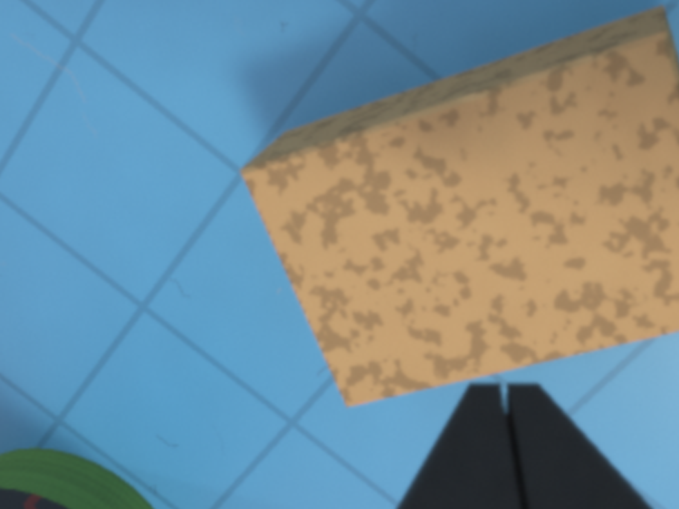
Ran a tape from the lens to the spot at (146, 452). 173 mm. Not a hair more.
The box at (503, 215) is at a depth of 116 mm.
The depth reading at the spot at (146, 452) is 173 mm.
